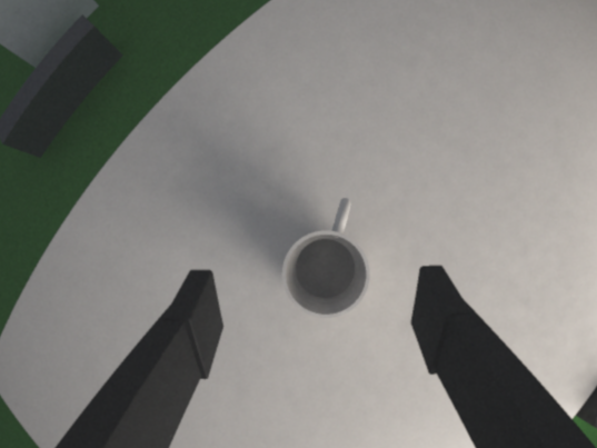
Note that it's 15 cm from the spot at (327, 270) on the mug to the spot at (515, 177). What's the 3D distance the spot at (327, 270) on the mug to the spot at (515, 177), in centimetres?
15
